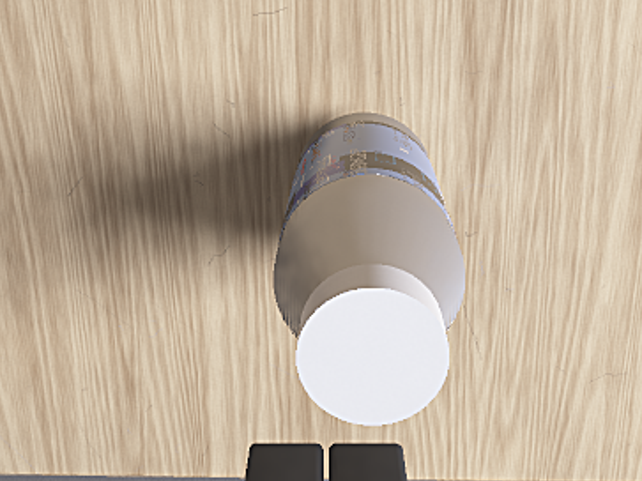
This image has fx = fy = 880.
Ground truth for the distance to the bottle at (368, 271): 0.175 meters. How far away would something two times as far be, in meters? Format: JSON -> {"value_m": 0.35}
